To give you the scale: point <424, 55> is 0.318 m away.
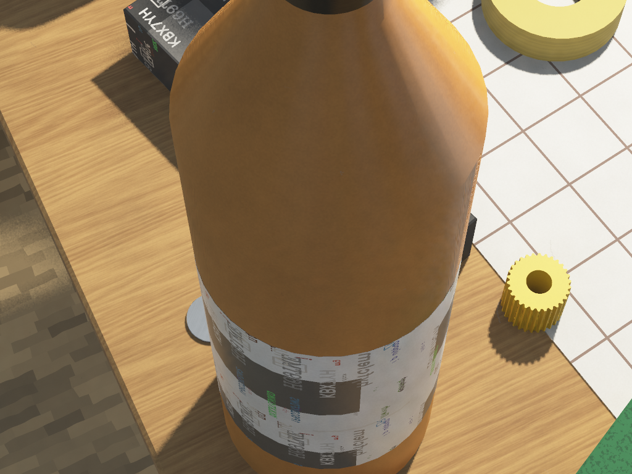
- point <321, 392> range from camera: 0.418 m.
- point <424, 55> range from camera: 0.318 m.
